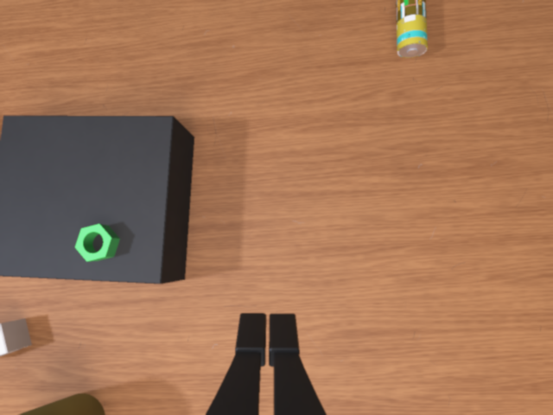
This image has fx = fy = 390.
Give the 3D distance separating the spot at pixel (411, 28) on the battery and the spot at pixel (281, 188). 18.1 centimetres
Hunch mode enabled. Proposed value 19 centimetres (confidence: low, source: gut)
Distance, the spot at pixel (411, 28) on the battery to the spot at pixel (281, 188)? 18.1 centimetres
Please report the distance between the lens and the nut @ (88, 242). 30.3 centimetres
